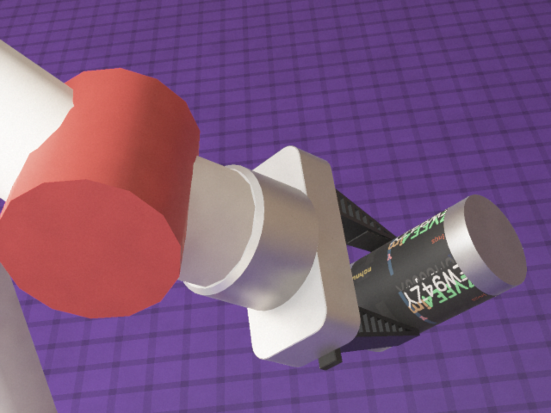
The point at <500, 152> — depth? Estimated at 131cm.
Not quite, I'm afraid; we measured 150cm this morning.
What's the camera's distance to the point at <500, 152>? That's given as 150cm.
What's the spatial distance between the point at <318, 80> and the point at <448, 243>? 112cm
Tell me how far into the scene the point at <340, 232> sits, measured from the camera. 63cm.
